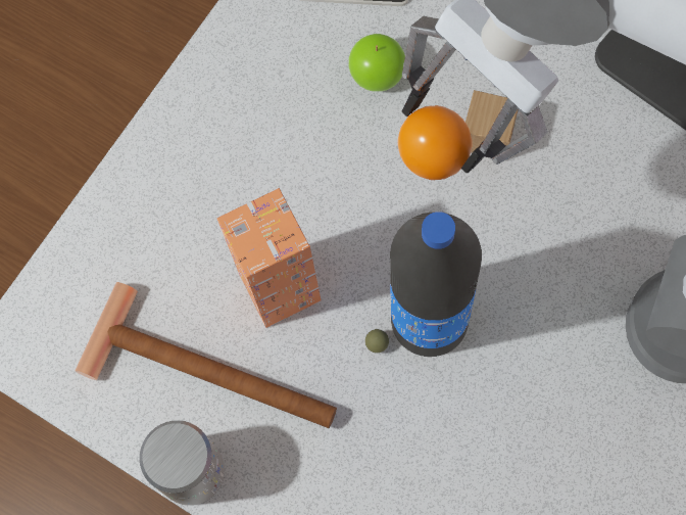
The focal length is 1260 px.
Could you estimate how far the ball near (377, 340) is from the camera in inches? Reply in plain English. The depth is 55 inches.
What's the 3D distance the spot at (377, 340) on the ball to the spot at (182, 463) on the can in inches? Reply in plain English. 10 inches
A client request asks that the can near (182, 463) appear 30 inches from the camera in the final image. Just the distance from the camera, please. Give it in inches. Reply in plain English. 50 inches or so.
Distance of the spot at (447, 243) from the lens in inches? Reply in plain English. 45 inches from the camera.
